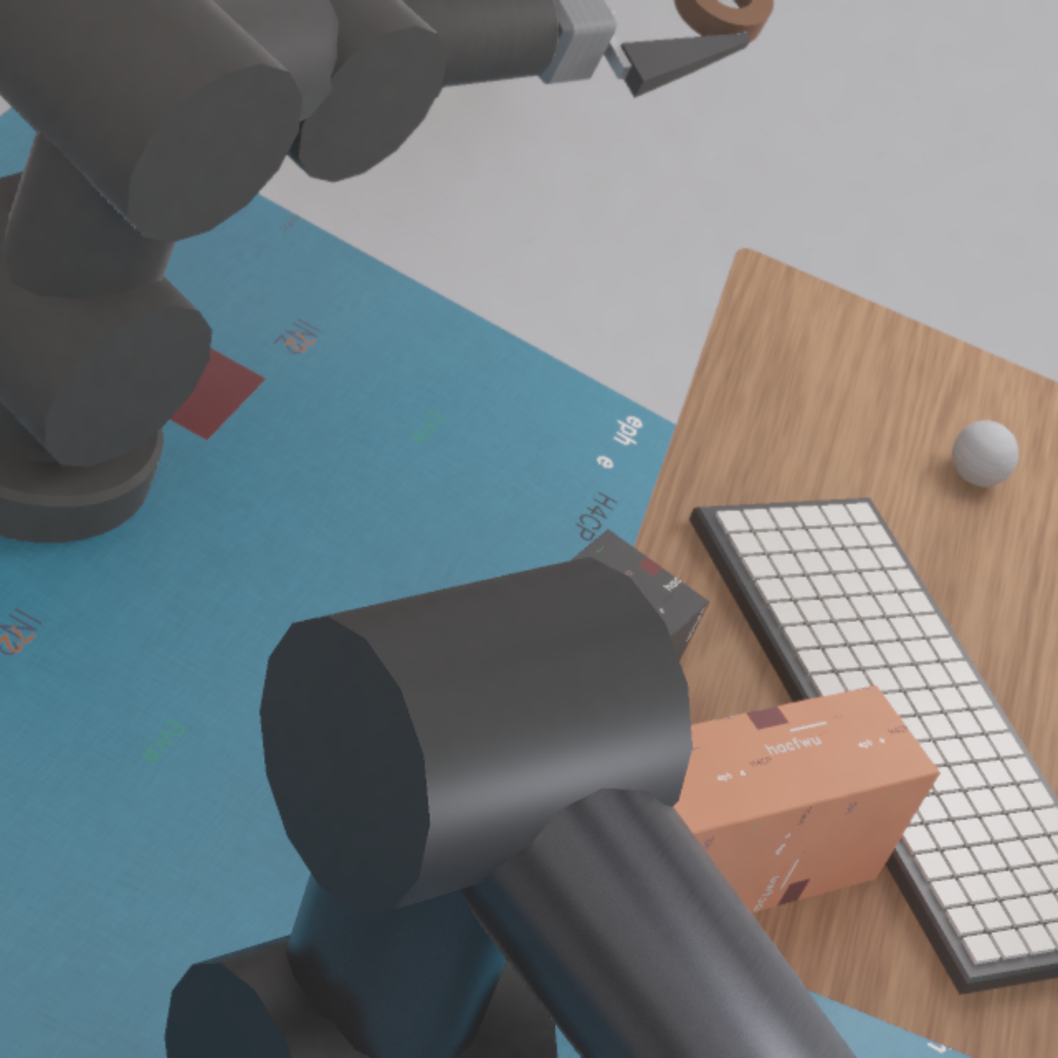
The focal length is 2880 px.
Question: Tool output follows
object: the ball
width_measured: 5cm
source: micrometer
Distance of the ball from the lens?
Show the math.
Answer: True span = 5.0 cm (given)
Edge pixels: (962, 476), (1008, 430)
Span in the image = √((1008 − 962)² + (476 − 430)²) = 65 px
Distance = focal length × true span ÷ span in the image = 2880 × 5.0 ÷ 65 = 221.5 cm
